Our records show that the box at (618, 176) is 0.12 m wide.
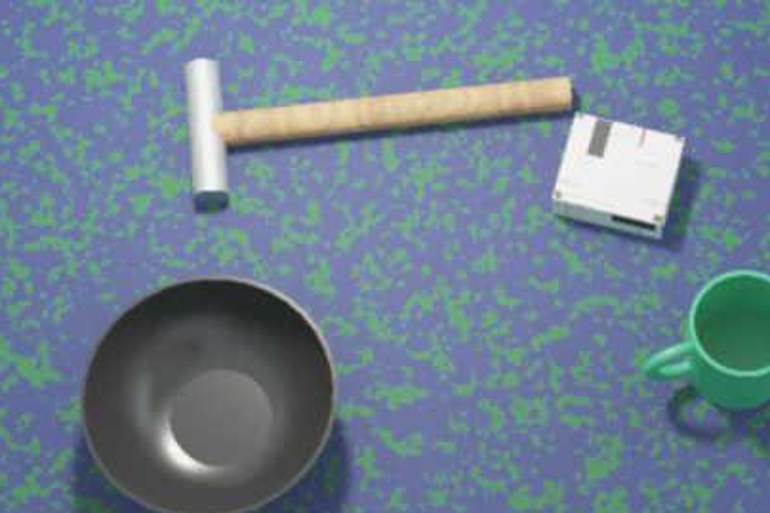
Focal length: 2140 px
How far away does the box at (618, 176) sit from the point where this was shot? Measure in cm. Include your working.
Actual size = 12.0 cm, as given
Edge pixels: (563, 162), (671, 188)
Size in the image = √((671 − 563)² + (188 − 162)²) = 111 px
Distance = focal length × actual size ÷ size in the image = 2140 × 12.0 ÷ 111 = 231.4 cm
